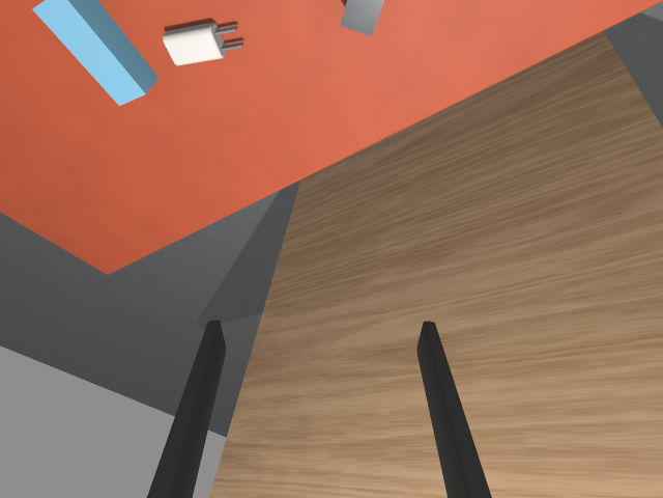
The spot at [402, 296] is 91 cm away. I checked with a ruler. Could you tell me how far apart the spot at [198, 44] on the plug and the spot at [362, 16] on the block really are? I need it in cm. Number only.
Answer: 17.2
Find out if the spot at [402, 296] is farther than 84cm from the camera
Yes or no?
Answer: Yes
